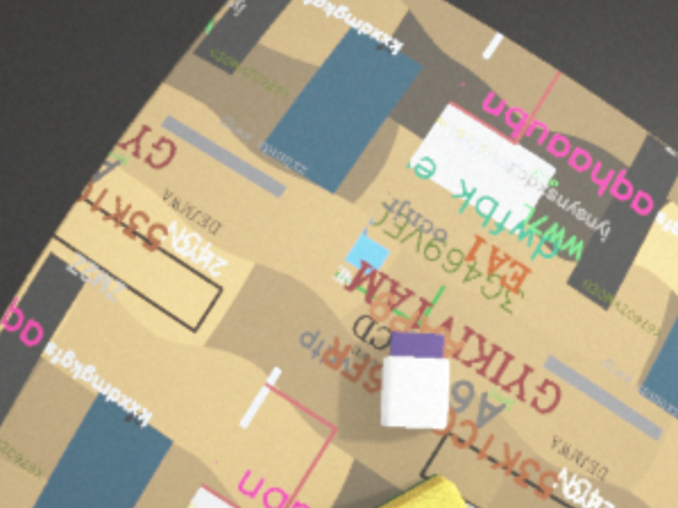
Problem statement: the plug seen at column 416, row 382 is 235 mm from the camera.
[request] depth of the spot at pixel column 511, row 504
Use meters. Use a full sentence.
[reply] Seen from the camera, the spot at pixel column 511, row 504 lies at a depth of 0.235 meters.
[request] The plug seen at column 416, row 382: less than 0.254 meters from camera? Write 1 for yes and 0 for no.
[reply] 1
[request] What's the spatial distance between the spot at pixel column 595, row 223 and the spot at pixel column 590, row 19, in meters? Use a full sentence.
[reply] Measured in 3D, the distance from the spot at pixel column 595, row 223 to the spot at pixel column 590, row 19 is 0.945 meters.
